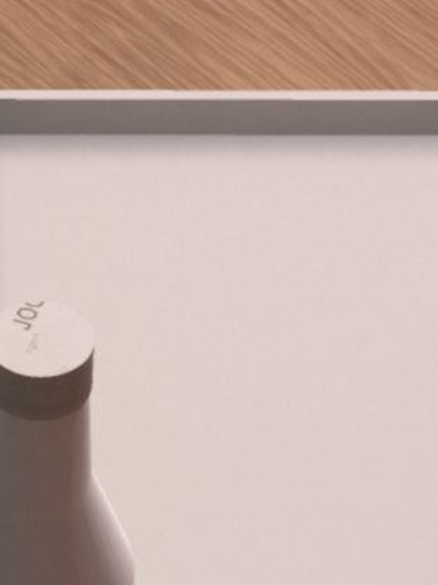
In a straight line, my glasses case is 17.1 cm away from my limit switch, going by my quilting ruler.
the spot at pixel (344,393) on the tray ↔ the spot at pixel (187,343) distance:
6.4 cm
